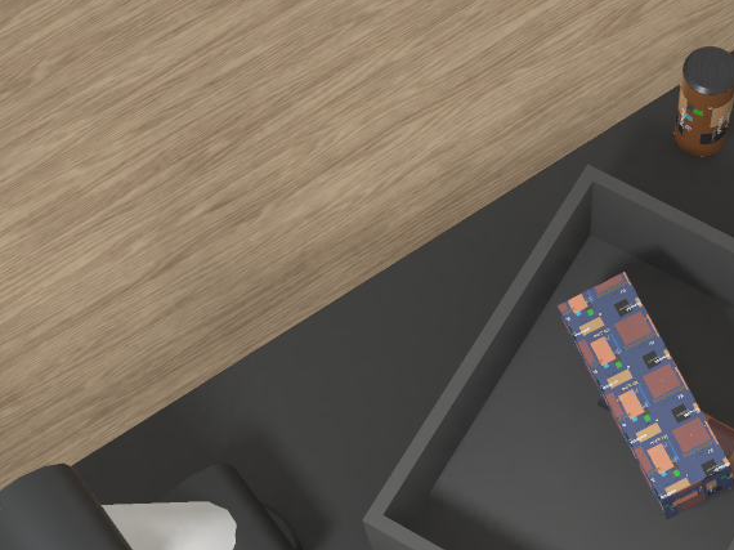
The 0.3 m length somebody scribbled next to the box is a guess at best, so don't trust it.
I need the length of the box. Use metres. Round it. 0.2 m
